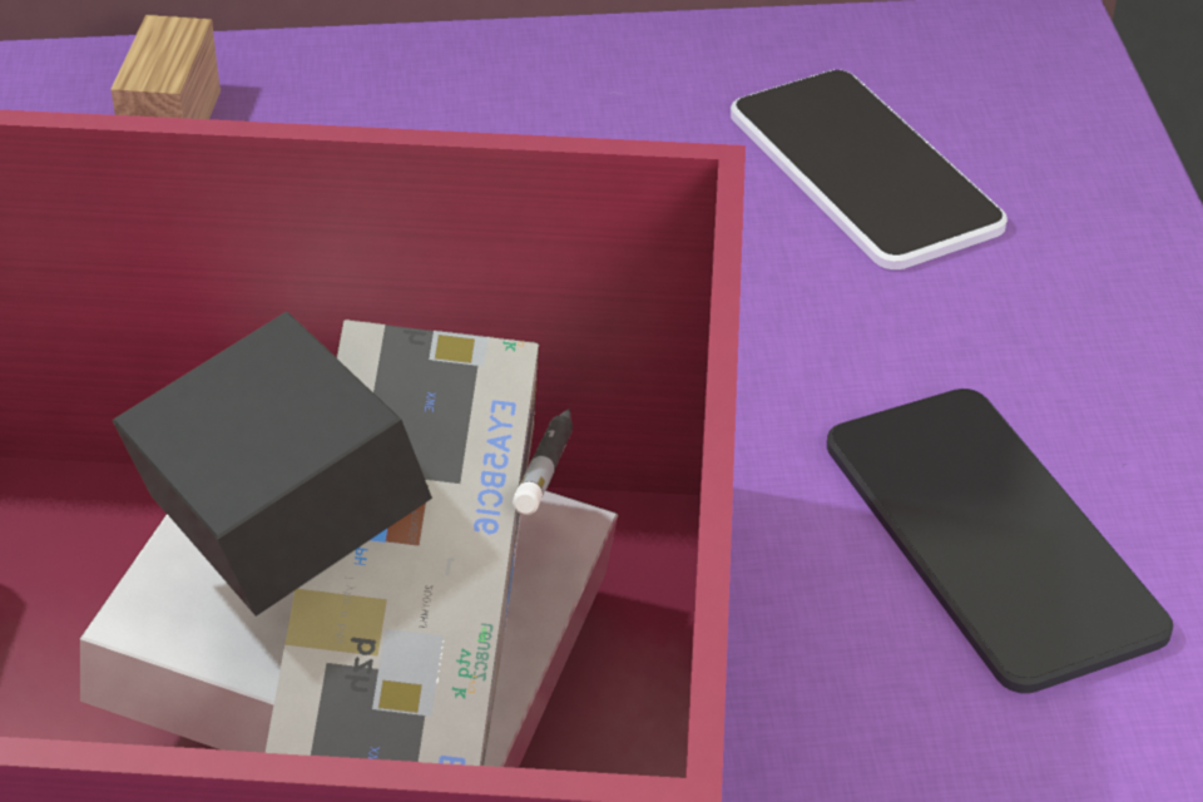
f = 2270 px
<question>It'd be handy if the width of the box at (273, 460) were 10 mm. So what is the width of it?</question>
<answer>around 79 mm</answer>
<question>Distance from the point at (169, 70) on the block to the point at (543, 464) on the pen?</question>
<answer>around 404 mm</answer>
